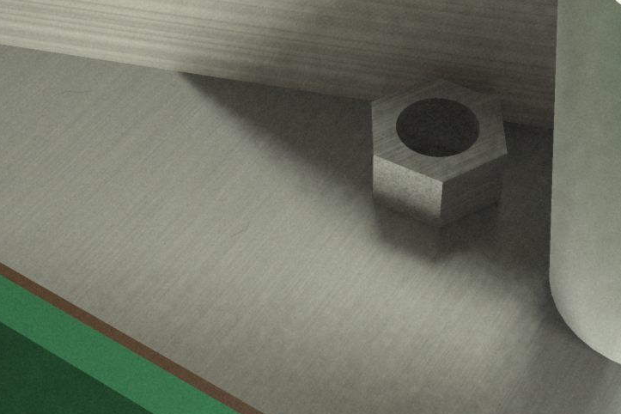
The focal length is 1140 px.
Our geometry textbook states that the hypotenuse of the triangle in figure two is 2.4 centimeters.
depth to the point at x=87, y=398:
99.8 centimeters
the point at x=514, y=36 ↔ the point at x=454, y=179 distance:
4.2 centimeters
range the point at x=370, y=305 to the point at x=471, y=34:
7.4 centimeters
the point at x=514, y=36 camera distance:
28.3 centimeters
